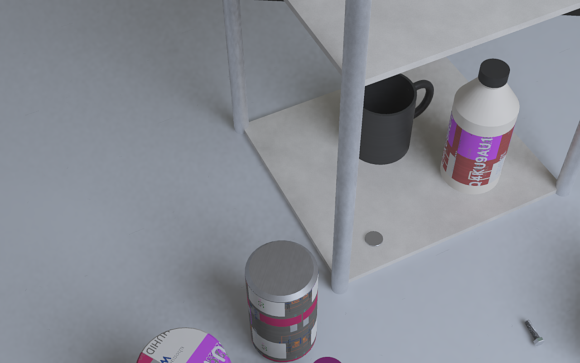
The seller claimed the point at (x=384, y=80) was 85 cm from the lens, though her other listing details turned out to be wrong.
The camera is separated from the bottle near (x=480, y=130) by 85.4 cm.
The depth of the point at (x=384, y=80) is 95.6 cm.
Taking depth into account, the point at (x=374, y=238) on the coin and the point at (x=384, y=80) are 19 cm apart.
